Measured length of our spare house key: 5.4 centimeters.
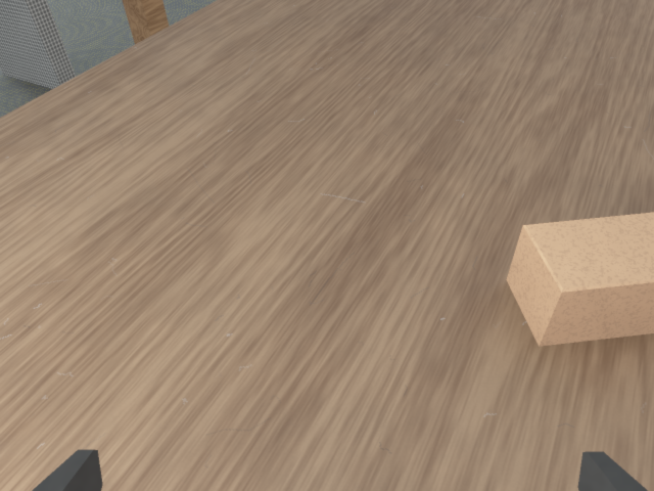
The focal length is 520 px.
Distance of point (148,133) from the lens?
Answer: 35.8 centimeters
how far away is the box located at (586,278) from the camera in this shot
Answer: 20.1 centimeters
